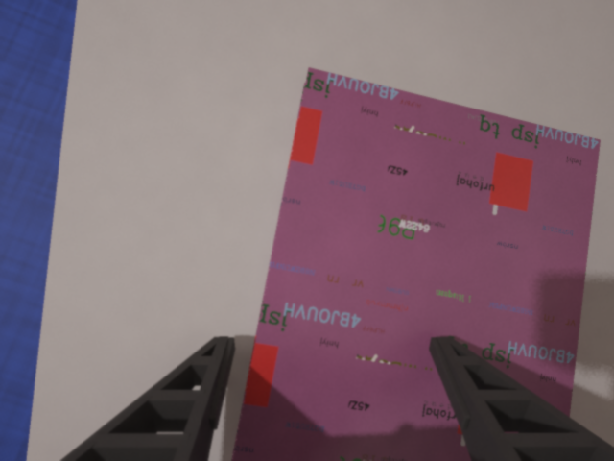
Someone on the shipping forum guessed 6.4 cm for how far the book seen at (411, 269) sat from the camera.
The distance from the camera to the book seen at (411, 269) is 13.6 cm.
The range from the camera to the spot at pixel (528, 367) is 13.9 cm.
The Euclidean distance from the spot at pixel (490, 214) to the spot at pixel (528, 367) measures 5.9 cm.
